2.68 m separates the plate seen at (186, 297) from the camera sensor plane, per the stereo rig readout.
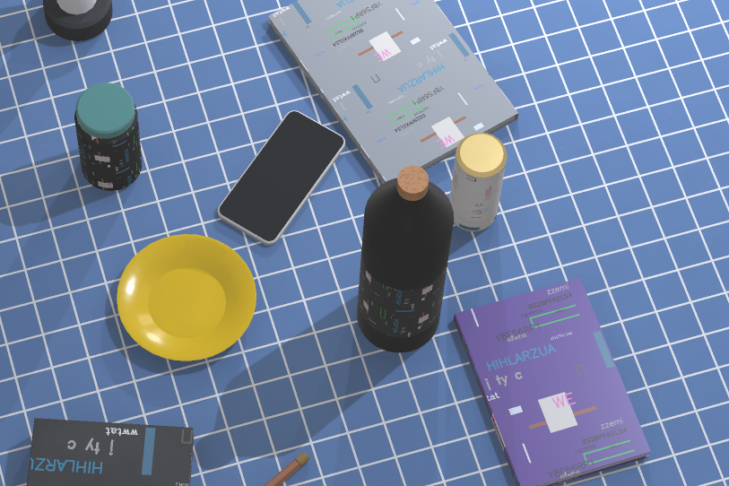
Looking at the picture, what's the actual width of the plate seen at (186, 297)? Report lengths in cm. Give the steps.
Distance from the camera ≈ 268.0 cm, as given
Endpoints: (117, 297), (256, 297)
Size in the image = 256 - 117 = 139 px
Focal length ≈ 2530 px
Real size = distance from the camera * size in the image / focal length = 268.0 * 139 / 2530 = 14.7 cm
